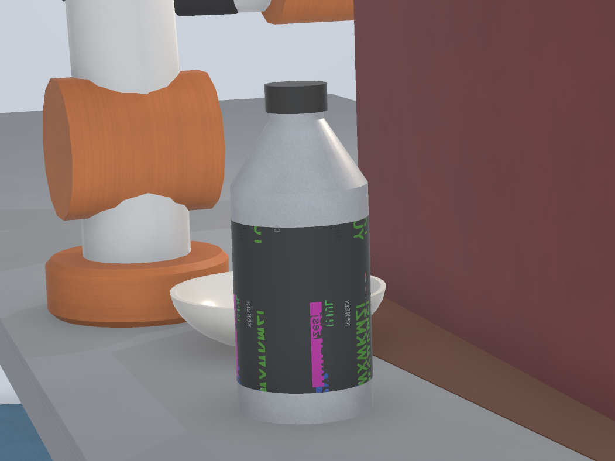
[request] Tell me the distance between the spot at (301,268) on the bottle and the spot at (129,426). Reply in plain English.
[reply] Roughly 11.3 cm.
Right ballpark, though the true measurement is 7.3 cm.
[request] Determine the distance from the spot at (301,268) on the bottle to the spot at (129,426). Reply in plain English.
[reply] You said it's 7.3 cm.
